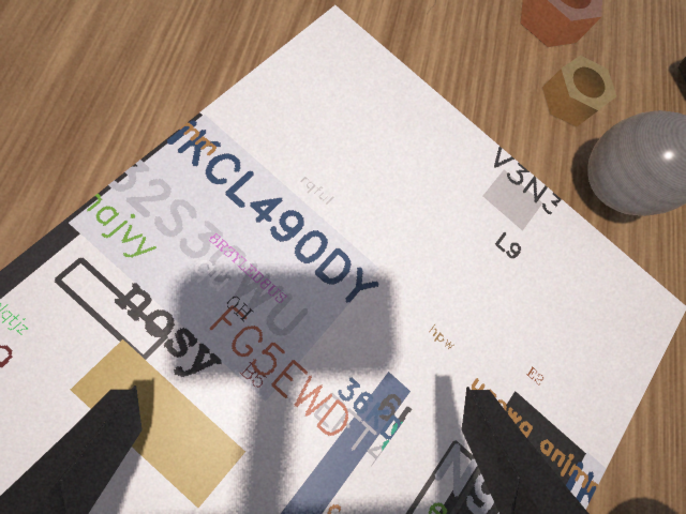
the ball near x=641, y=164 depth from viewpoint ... 15.7 centimetres
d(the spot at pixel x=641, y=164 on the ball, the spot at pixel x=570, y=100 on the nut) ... 4.8 centimetres
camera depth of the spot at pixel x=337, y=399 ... 14.6 centimetres
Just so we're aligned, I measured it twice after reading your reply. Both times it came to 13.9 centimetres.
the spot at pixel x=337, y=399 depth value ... 13.9 centimetres
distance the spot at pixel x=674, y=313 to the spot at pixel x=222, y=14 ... 22.6 centimetres
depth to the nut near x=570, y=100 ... 17.8 centimetres
